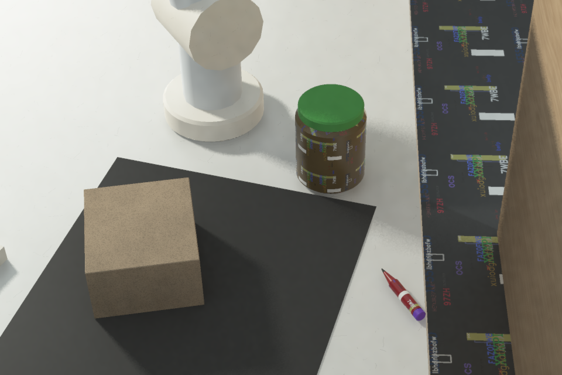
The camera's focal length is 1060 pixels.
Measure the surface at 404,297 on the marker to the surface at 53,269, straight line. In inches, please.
16.6 in
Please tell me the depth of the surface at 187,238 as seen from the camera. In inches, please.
47.1 in
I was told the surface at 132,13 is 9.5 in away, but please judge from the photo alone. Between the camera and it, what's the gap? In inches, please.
66.5 in
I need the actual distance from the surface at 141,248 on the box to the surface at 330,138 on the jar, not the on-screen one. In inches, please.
10.7 in
